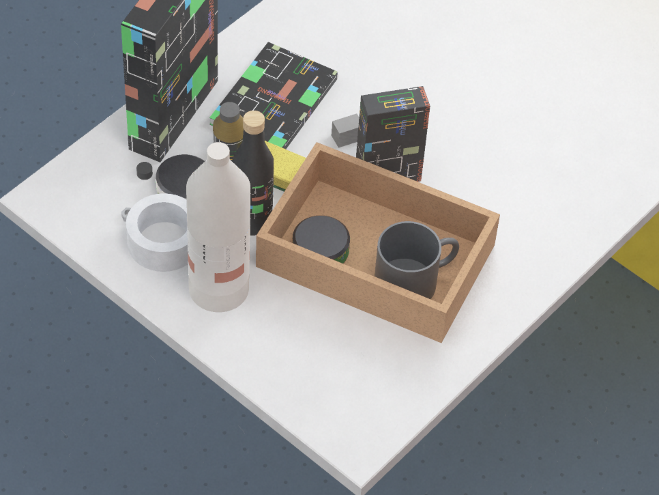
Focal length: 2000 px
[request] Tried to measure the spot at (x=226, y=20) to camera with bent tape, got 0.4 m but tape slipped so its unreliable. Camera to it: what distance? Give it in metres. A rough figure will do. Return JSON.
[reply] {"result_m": 4.4}
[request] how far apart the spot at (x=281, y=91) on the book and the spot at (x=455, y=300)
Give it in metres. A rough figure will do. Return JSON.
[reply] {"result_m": 0.5}
